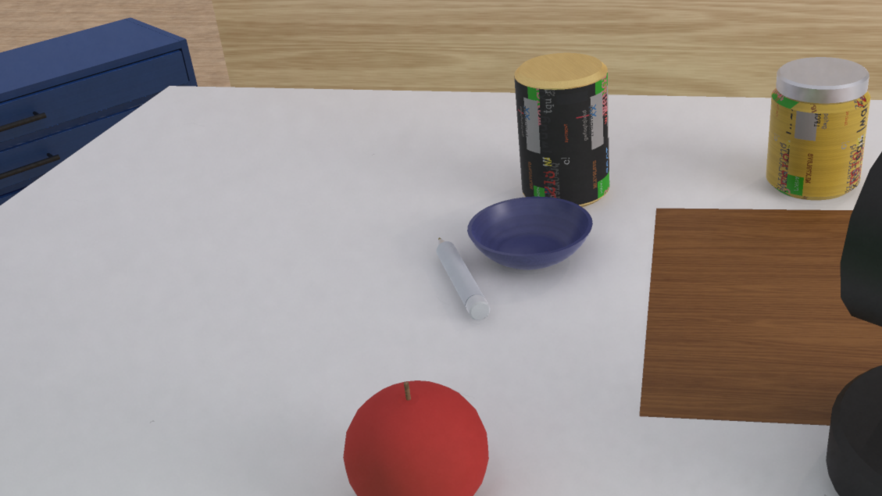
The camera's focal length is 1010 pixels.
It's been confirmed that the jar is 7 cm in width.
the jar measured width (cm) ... 7
